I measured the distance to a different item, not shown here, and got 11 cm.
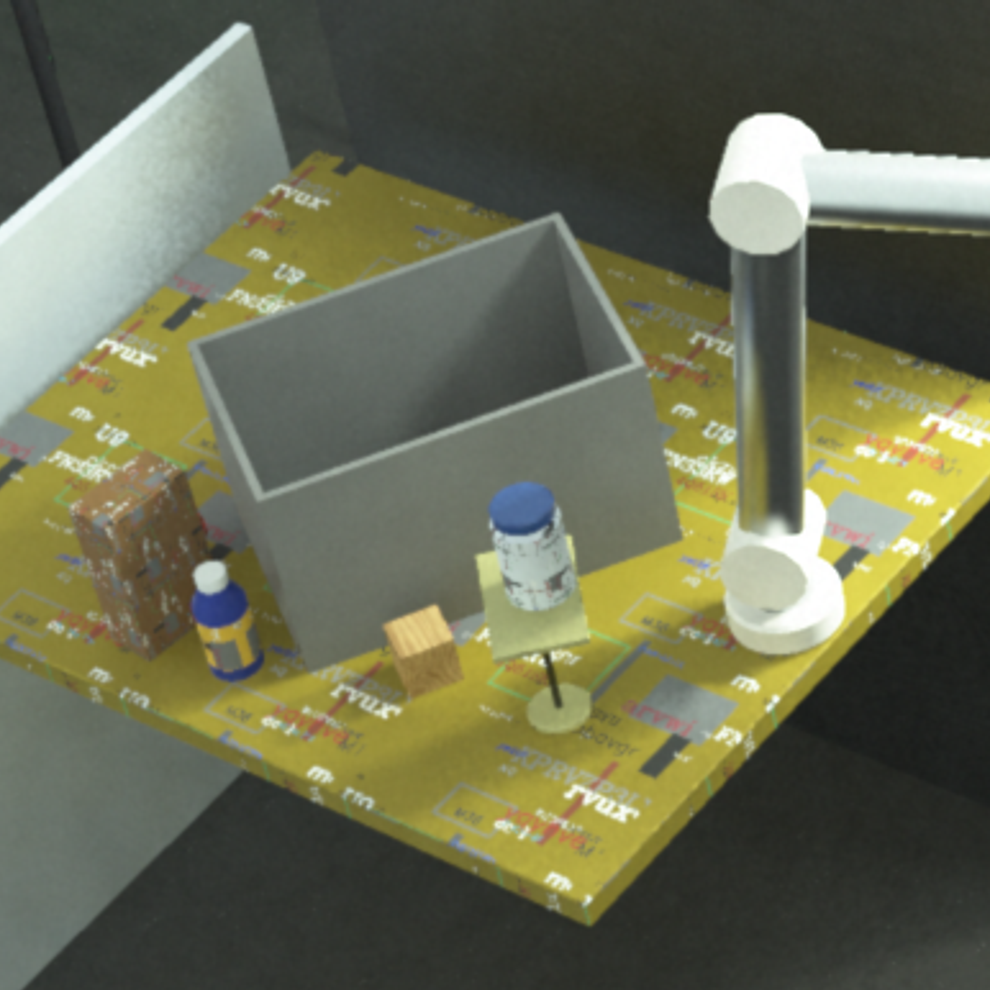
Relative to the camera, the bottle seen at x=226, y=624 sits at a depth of 432 cm.
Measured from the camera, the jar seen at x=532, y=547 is 408 cm away.
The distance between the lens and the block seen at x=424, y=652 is 427 cm.
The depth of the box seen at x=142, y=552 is 434 cm.
